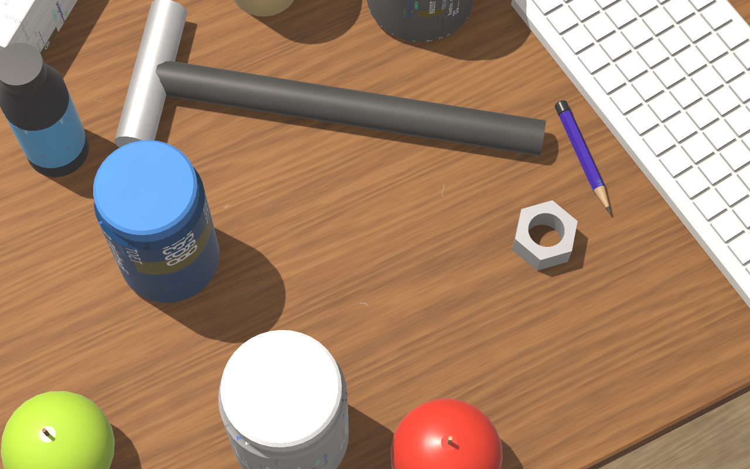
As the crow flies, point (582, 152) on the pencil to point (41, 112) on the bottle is 14.4 inches.
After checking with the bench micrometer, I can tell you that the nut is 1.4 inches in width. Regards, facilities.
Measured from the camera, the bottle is 32.5 inches away.
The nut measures 1.4 inches across.
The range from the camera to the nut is 34.7 inches.
